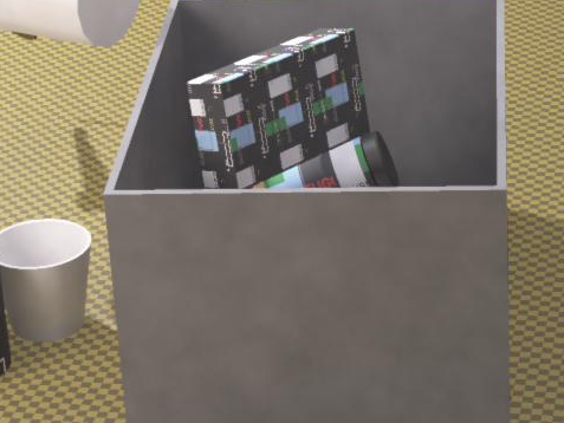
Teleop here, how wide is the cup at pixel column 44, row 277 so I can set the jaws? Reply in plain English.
Around 0.07 m, I'd say.
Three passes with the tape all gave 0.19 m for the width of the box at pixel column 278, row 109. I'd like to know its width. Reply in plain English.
I'll go with the given 0.19 m.
